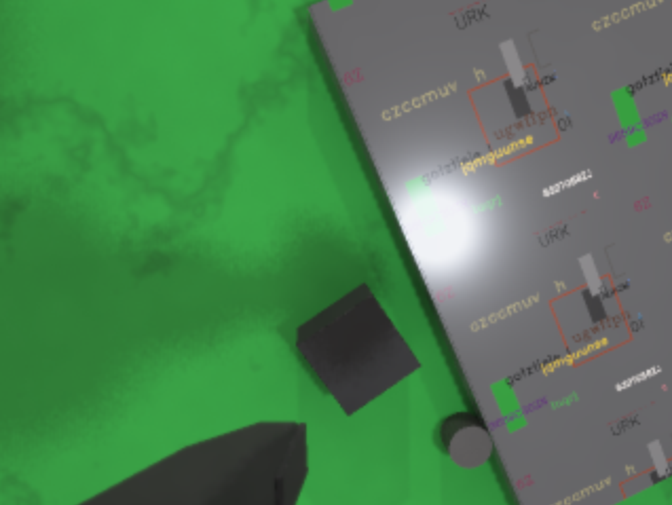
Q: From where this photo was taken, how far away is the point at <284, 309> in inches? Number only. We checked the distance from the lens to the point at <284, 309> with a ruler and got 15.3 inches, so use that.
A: 15.3
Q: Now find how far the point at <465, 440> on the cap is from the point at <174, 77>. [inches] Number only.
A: 9.5
